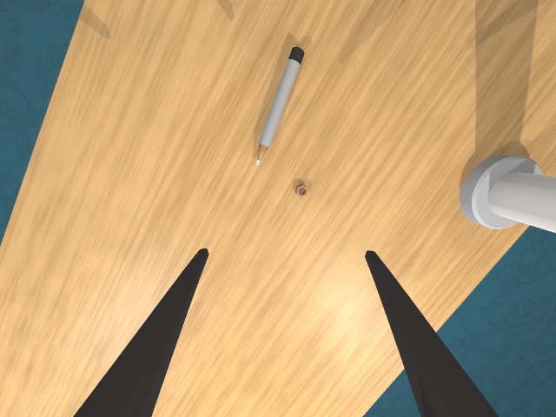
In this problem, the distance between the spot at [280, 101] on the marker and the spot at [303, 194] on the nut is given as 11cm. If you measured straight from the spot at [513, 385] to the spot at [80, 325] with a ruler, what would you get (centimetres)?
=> 245.4
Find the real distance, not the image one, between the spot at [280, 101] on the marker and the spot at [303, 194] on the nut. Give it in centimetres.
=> 11
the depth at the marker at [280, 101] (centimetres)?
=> 24.7
